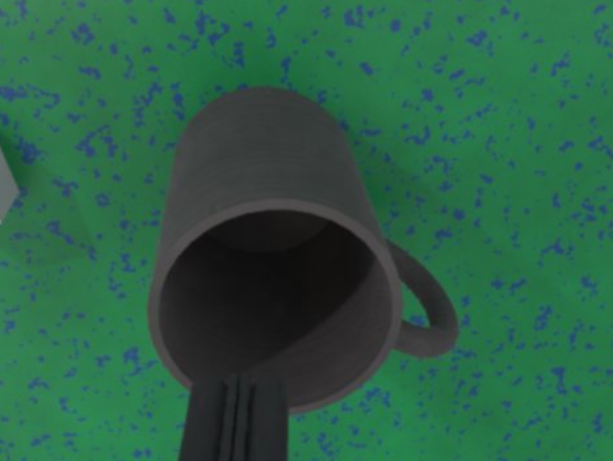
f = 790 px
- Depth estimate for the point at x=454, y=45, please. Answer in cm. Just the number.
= 29.7
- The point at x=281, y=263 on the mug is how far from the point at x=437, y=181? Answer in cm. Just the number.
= 7.1
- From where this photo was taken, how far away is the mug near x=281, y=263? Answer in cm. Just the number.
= 31.4
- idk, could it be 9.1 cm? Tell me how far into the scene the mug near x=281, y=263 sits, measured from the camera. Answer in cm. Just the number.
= 31.4
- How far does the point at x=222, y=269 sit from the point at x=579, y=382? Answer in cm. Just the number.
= 18.4
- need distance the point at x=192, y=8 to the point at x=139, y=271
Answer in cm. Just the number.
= 10.9
